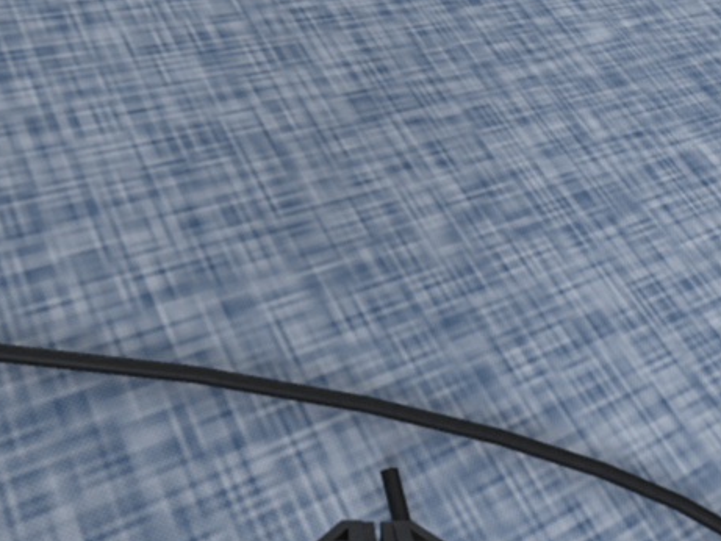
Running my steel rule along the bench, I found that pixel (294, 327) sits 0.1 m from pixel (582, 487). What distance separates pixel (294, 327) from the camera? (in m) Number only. 0.209
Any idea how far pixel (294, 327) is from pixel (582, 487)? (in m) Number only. 0.1
